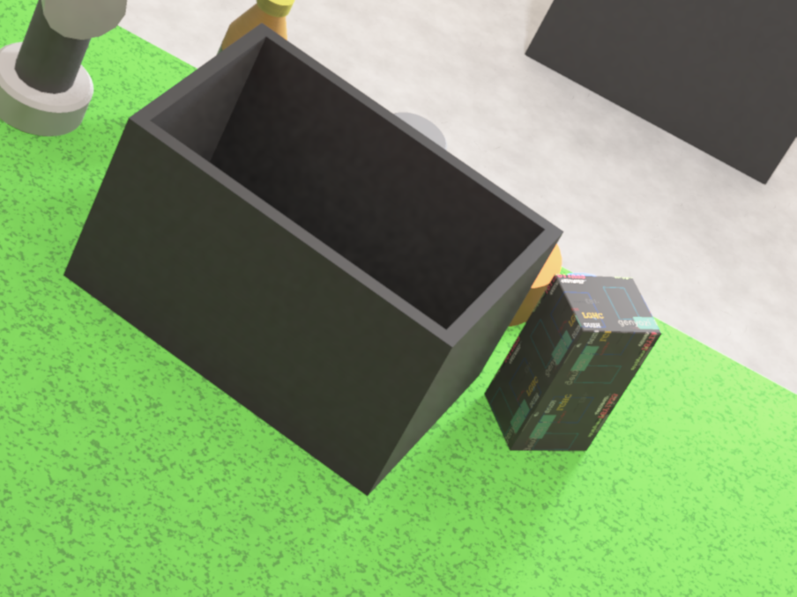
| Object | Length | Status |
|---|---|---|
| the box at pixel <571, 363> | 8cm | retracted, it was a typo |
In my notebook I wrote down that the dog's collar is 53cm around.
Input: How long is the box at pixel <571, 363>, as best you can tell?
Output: I'd say 16cm.
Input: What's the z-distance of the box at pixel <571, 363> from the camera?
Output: The depth is 194cm.
